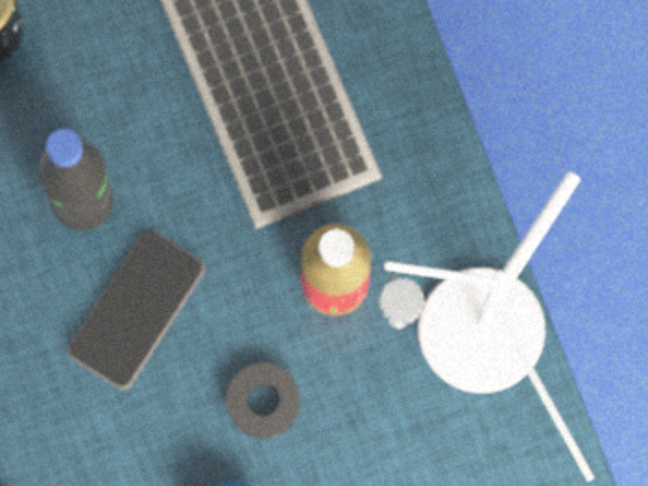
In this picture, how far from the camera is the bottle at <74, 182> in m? 2.77
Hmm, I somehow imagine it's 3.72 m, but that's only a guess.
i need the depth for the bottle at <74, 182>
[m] 2.77
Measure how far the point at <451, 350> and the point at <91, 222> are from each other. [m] 0.36
